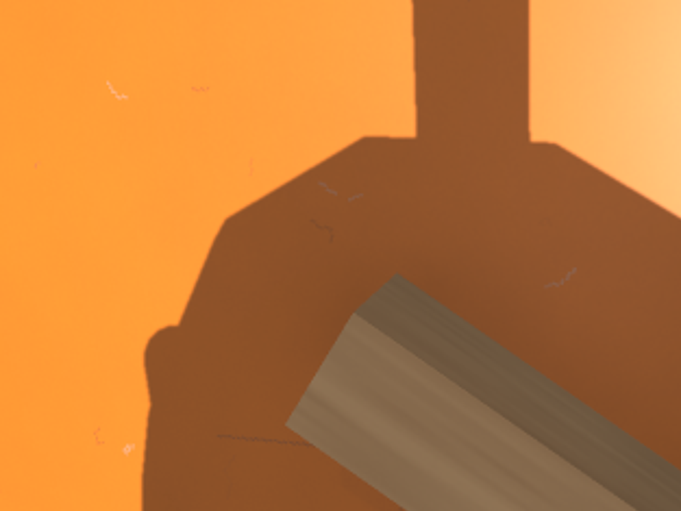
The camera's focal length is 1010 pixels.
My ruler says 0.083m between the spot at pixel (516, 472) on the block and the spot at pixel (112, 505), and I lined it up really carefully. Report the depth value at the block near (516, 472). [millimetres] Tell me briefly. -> Depth: 130 millimetres.
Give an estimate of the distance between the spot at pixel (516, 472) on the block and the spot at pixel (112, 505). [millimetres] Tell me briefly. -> Using the given value, 83 millimetres.
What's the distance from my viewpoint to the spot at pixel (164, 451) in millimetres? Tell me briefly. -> The camera is 174 millimetres from the spot at pixel (164, 451).
